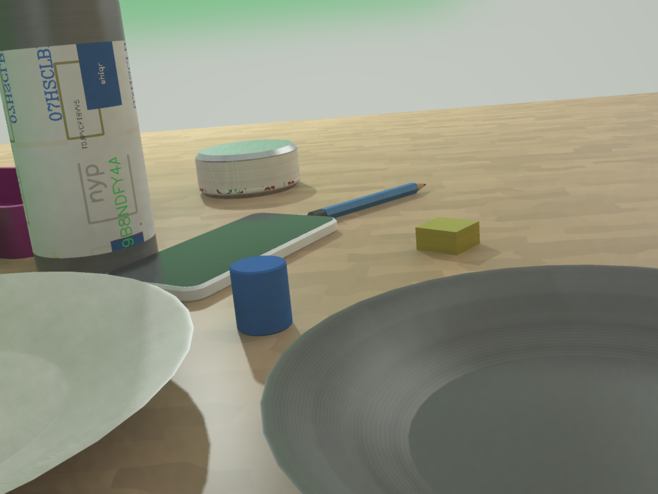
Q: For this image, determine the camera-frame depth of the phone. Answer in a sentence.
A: I'd estimate 0.424 m.
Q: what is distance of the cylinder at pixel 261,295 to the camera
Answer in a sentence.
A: It's about 0.308 m away.
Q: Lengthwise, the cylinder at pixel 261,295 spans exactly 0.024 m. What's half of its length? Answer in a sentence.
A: That comes to 0.012 m.
